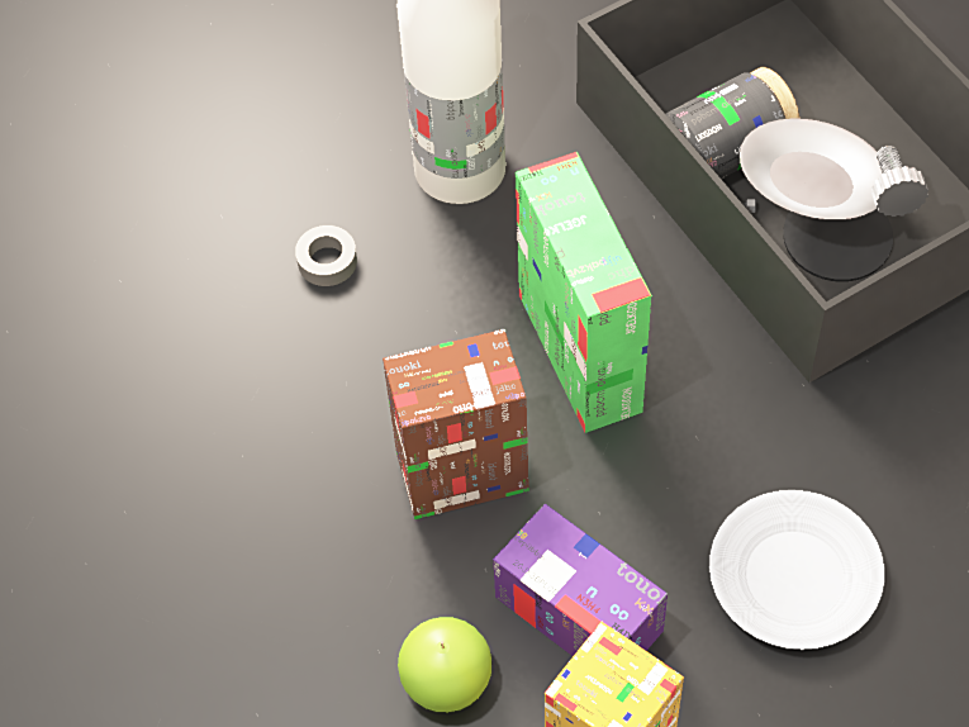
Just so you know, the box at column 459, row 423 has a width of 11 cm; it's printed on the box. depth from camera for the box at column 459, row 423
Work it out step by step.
Actual span = 11.0 cm, as given
Edges: (394, 439), (526, 408)
Apparent span = √((526 - 394)² + (439 - 408)²) = 136 px
Focal length ≈ 1970 px
Distance from the camera = focal length · actual span / apparent span = 1970 · 11.0 / 136 = 159.3 cm
